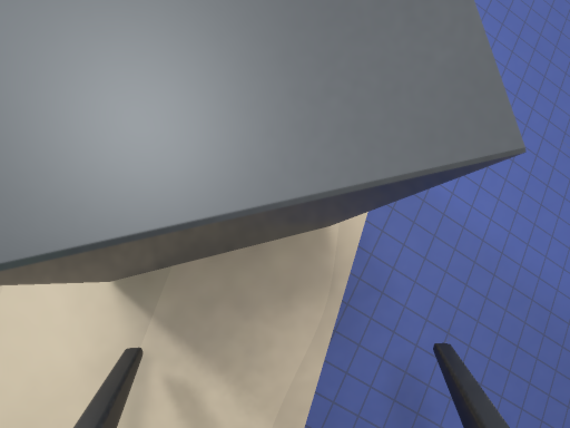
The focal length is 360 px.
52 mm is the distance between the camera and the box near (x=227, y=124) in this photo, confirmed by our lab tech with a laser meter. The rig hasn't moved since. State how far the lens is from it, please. 52 mm
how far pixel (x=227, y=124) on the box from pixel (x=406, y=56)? About 35 mm
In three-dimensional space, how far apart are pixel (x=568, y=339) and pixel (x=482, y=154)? About 181 mm
